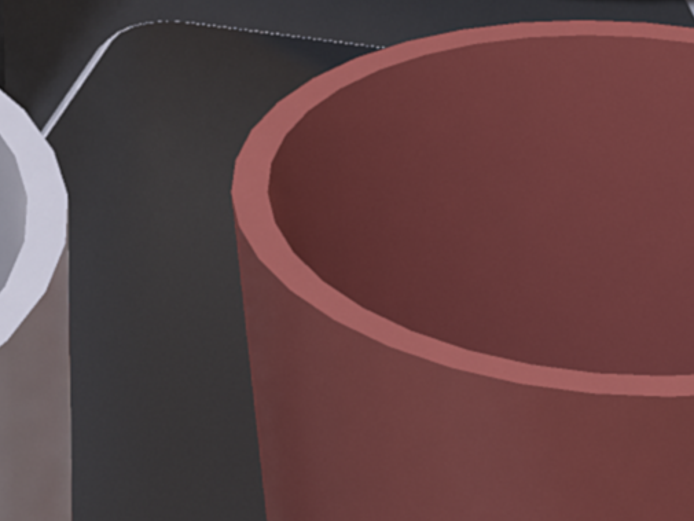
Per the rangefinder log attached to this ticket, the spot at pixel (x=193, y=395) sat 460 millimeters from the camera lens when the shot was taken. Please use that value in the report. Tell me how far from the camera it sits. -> 460 millimeters
